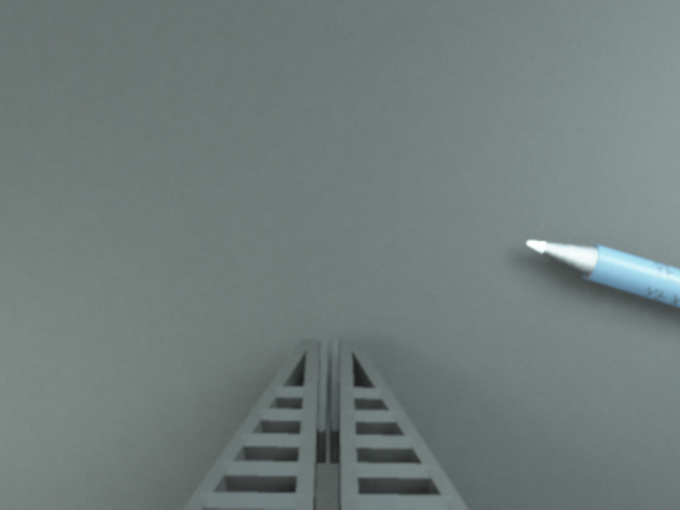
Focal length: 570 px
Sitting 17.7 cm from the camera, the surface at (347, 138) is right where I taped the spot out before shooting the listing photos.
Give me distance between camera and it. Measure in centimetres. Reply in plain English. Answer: The distance between the lens and the surface at (347, 138) is 17.7 cm.
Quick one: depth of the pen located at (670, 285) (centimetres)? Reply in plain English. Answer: Relative to the camera, the pen located at (670, 285) sits at a depth of 15.8 cm.
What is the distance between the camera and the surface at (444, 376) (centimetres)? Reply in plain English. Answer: Relative to the camera, the surface at (444, 376) sits at a depth of 16.3 cm.
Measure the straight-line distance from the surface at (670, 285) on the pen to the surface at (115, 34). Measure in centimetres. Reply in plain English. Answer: Going straight from the surface at (670, 285) on the pen to the surface at (115, 34) covers 18.4 cm.
